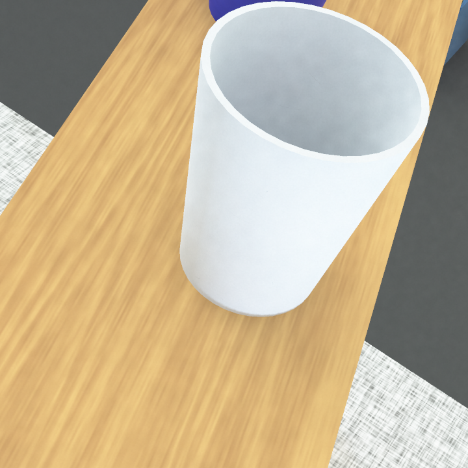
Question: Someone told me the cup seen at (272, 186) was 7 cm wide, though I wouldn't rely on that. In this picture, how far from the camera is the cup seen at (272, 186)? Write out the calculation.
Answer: Physical size ≈ 7.4 cm
Edge pixels: (190, 150), (394, 172)
Size in pixels = √((394 - 190)² + (172 - 150)²) = 205 px
Focal length ≈ 1080 px
Distance from the camera = focal length × physical size / size in pixels = 1080 × 7.4 / 205 = 39.0 cm
